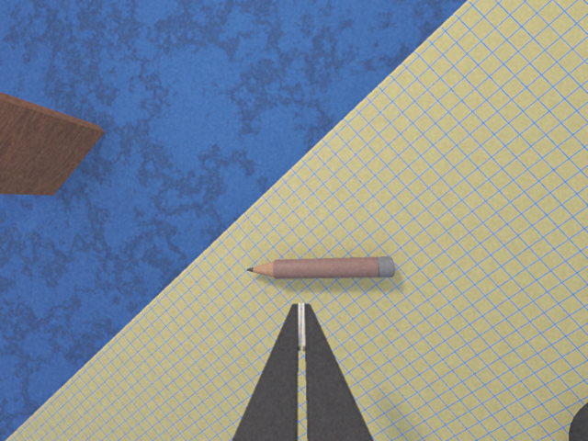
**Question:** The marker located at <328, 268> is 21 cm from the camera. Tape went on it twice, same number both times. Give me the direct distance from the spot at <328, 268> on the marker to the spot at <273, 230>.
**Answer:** 7.2 cm

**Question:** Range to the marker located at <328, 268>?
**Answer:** 21 cm

